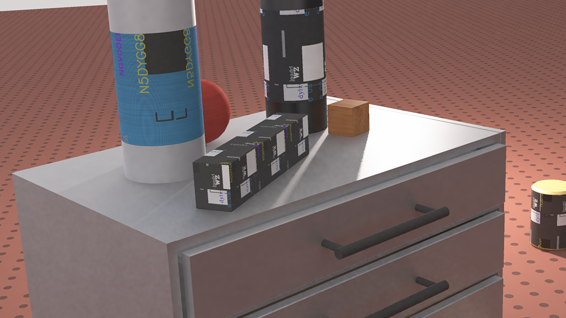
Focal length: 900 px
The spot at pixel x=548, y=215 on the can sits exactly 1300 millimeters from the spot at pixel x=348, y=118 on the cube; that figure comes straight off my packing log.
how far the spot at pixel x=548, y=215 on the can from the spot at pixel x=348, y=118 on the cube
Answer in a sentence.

It comes to 1300 millimeters.

